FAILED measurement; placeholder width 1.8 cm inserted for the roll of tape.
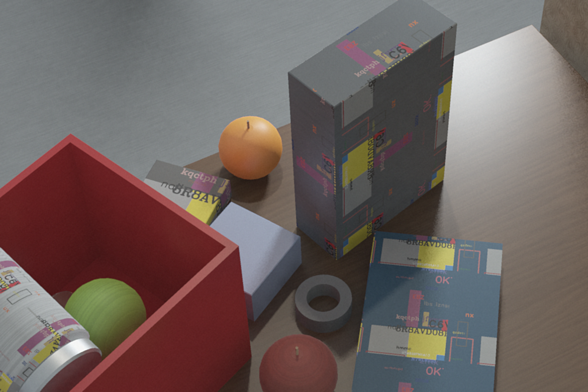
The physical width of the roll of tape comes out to 5.3 cm.
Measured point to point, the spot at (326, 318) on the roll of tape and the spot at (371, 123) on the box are 18.8 cm apart.
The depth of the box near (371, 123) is 112.2 cm.
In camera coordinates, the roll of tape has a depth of 116.5 cm.
